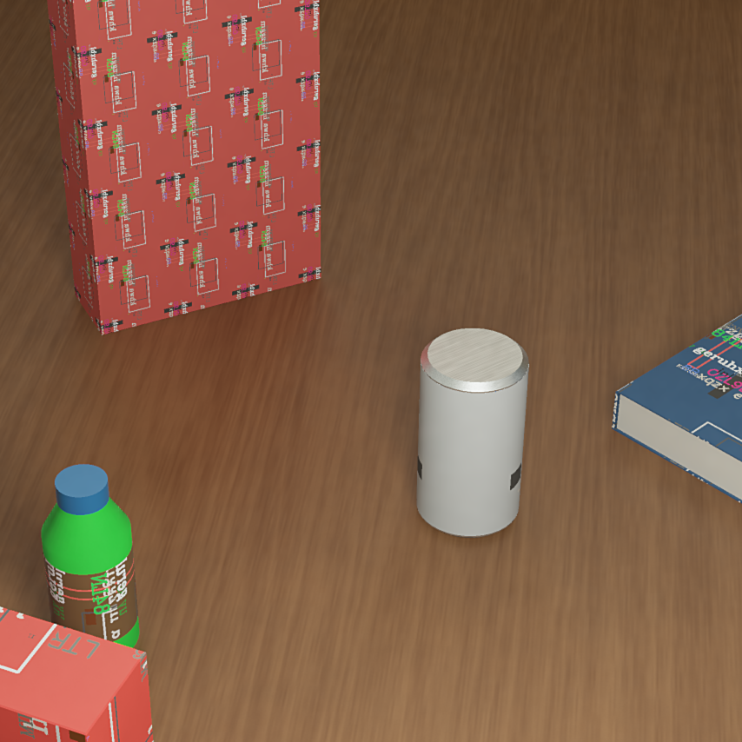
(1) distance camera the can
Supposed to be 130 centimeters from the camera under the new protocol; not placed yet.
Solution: Maybe 116.8 centimeters.
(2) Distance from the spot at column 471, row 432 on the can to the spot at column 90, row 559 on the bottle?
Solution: Estimated: 24.8 centimeters.
